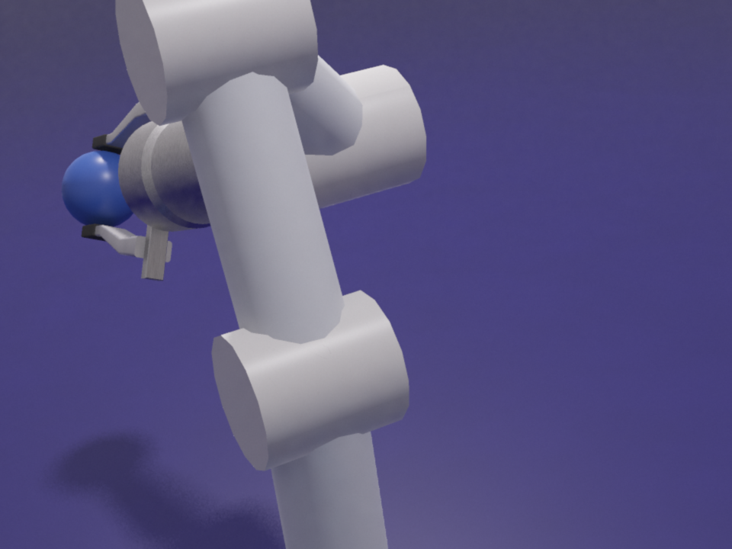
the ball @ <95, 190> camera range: 0.759 meters.
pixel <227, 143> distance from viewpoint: 0.463 meters.
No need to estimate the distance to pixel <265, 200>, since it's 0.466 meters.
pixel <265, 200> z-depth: 0.466 meters.
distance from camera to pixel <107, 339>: 0.951 meters.
